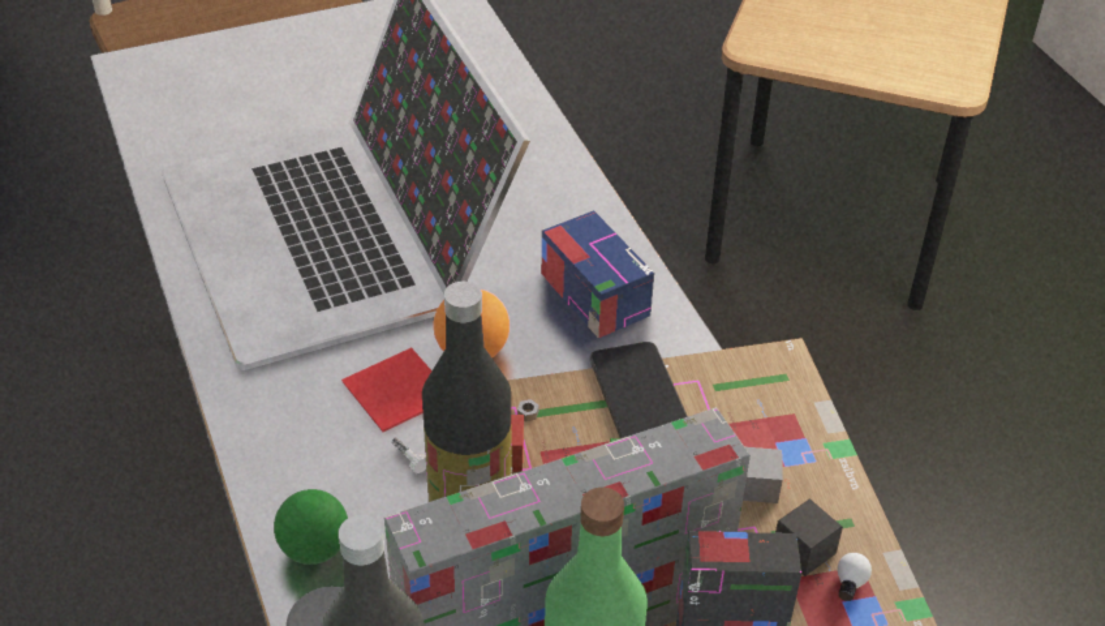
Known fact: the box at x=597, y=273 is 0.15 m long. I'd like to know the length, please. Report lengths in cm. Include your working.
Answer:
Physical size = 15.0 cm (your figure)
Answer: 15.0 cm
